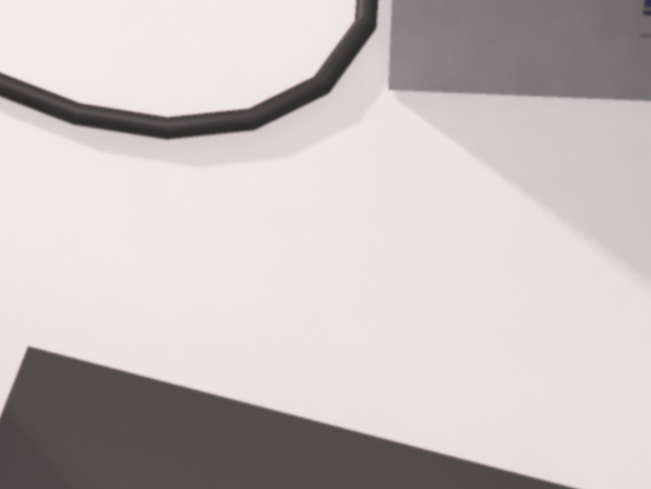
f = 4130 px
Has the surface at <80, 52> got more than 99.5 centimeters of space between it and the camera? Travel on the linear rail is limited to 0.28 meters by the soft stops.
No

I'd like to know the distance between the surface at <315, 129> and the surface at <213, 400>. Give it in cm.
About 6.7 centimeters

